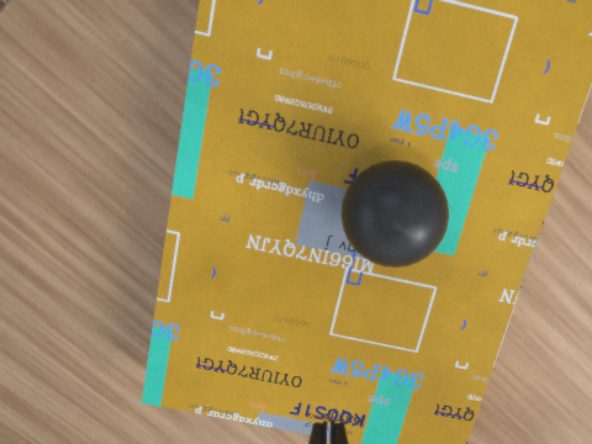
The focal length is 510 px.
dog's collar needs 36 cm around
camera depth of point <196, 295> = 23.9 cm
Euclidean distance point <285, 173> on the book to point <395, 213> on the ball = 6.1 cm
